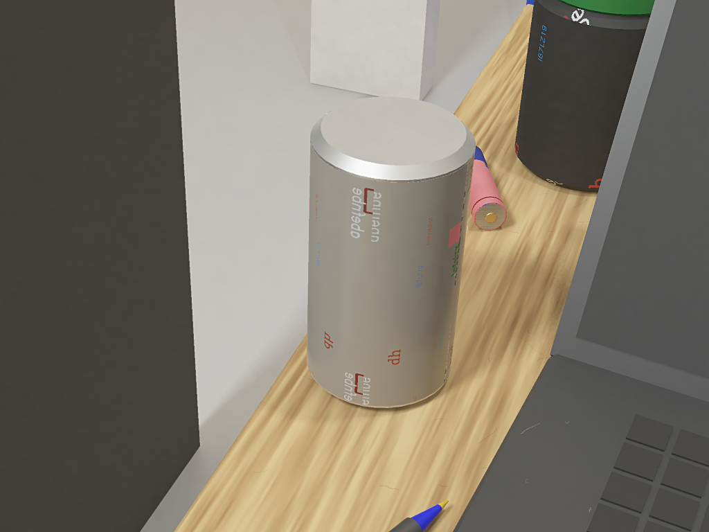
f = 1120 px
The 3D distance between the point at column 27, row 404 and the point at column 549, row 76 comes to 53.9 centimeters.
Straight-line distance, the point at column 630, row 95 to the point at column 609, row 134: 12.4 centimeters.
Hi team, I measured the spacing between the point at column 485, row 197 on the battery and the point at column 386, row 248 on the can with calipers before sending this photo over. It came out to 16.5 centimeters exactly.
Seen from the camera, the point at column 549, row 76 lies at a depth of 56.4 centimeters.
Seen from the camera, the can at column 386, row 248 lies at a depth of 39.9 centimeters.
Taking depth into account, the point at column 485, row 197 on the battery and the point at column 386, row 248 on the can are 16.5 centimeters apart.
